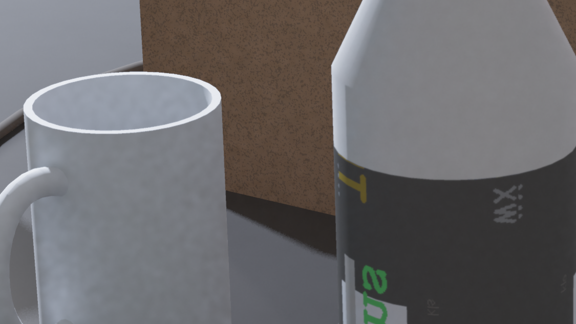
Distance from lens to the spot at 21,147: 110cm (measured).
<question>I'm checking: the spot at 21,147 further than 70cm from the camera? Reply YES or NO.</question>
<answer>YES</answer>
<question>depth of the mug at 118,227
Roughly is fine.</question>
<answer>82cm</answer>
